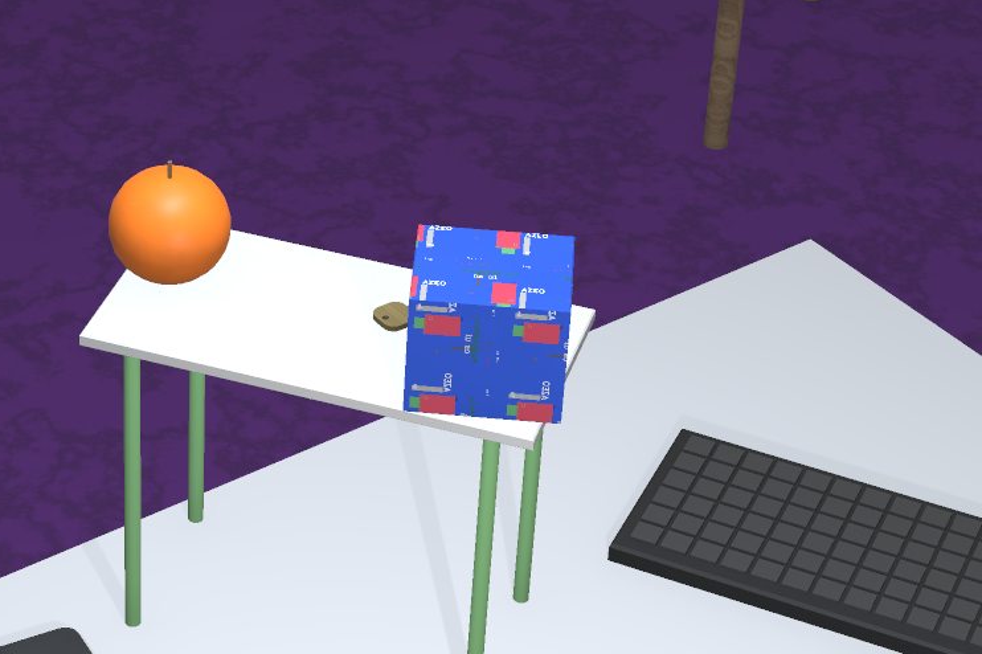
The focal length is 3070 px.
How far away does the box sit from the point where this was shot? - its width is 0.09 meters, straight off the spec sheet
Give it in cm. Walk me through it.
Actual size ≈ 9.0 cm, as given
Opposite edges: (407, 317), (568, 330)
Size in the image = √((568 - 407)² + (330 - 317)²) = 162 px
Distance = focal length × actual size / size in the image = 3070 × 9.0 / 162 = 170.6 cm
